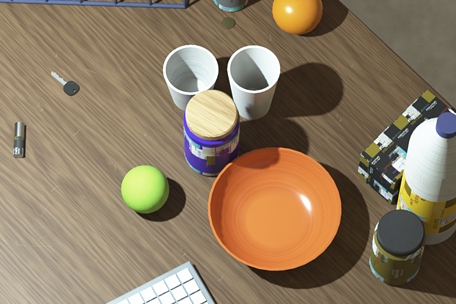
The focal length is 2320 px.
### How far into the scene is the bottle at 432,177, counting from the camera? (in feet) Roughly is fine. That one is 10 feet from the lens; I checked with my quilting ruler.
10 feet.

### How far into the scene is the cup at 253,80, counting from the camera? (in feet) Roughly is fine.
11 feet.

